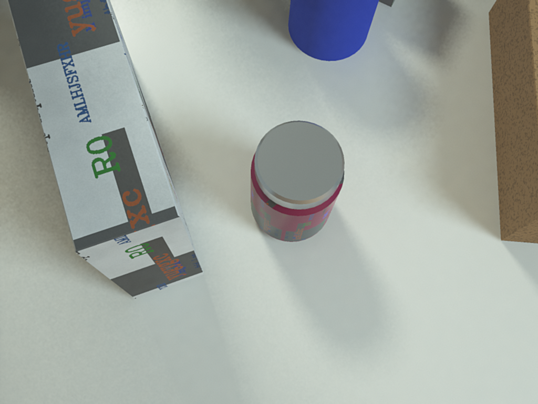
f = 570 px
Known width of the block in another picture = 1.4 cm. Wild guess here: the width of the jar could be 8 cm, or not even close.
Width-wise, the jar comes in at 6 cm.
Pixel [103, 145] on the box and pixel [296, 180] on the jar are 13 cm apart.
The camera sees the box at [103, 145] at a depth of 31 cm.
